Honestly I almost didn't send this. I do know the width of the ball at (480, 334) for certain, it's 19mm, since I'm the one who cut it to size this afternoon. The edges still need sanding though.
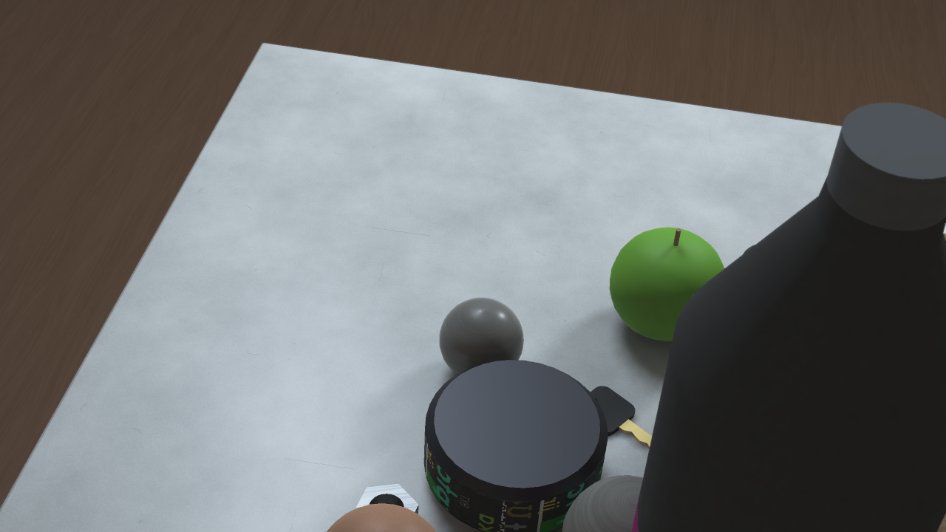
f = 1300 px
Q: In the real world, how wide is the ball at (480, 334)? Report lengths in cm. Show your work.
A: True size ≈ 1.9 cm, as given
So the width is 1.9 cm.
